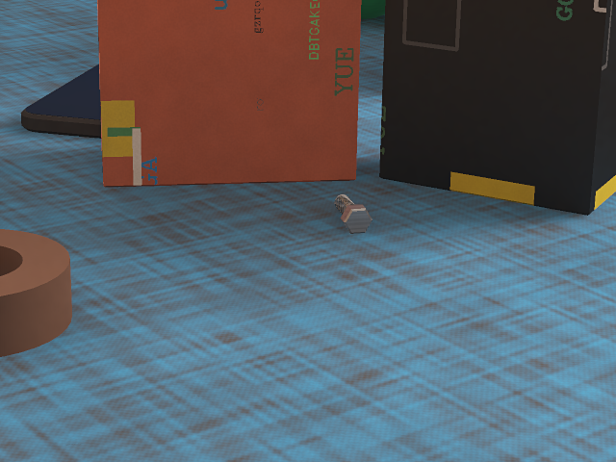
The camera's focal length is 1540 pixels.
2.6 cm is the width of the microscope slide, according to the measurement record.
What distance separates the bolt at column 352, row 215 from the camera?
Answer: The depth is 54.9 cm.
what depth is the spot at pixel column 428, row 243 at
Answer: Depth: 54.3 cm.
